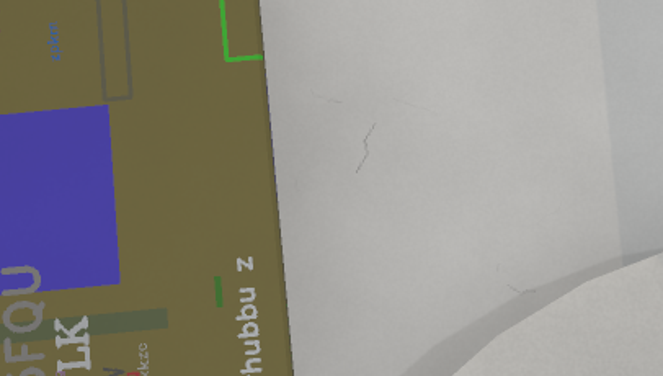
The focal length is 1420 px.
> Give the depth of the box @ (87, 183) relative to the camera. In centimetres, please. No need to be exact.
The box @ (87, 183) sits about 27 cm away.
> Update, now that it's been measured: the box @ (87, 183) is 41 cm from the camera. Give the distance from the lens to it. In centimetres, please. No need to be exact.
The camera is 41 cm from the box @ (87, 183).
